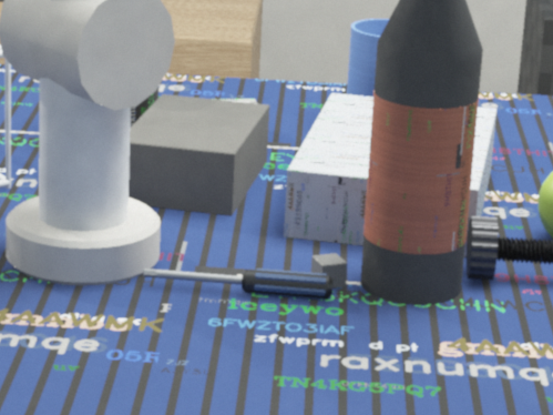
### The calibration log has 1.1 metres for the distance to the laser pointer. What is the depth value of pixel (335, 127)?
1.473 metres

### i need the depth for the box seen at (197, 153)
1.406 metres

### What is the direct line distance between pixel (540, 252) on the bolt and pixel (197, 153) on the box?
0.294 metres

